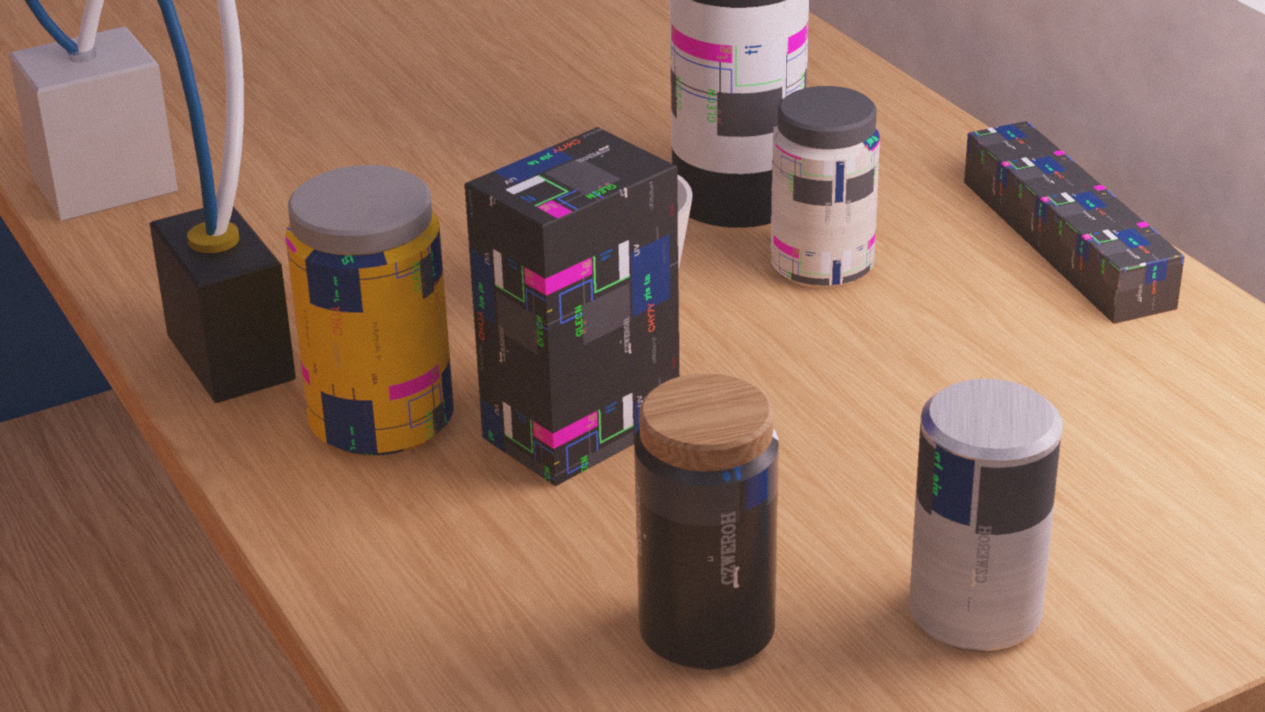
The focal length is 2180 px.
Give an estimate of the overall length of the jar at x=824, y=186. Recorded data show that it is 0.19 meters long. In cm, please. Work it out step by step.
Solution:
Real size = 19.0 cm (given)
So the length is 19.0 cm.
